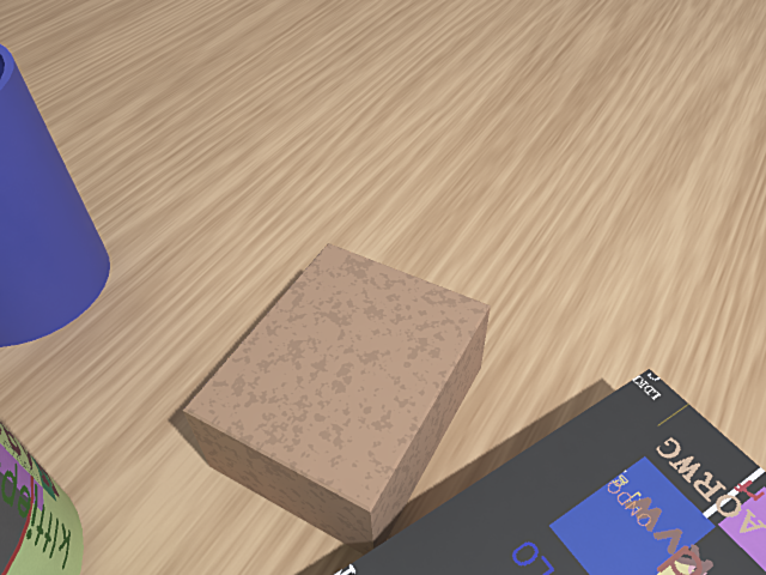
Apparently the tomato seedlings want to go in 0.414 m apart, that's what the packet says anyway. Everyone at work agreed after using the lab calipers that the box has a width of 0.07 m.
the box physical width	0.07 m
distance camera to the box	0.187 m
